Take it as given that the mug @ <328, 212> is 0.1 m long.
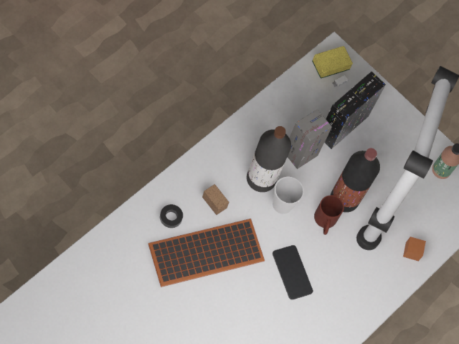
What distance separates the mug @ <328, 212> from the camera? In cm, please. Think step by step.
Real size = 10.0 cm (given)
Edge pixels: (320, 226), (337, 197)
Size in pixels = √((337 - 320)² + (226 - 197)²) = 34 px
Focal length ≈ 1150 px
Depth = focal length × real size / size in pixels = 1150 × 10.0 / 34 = 338.2 cm
